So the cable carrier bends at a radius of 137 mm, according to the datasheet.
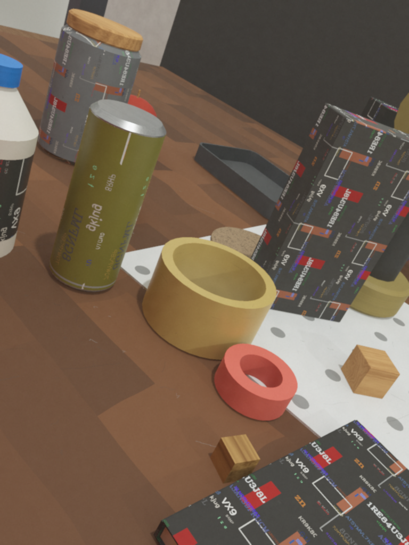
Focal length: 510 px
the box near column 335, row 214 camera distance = 424 mm
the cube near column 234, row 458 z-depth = 280 mm
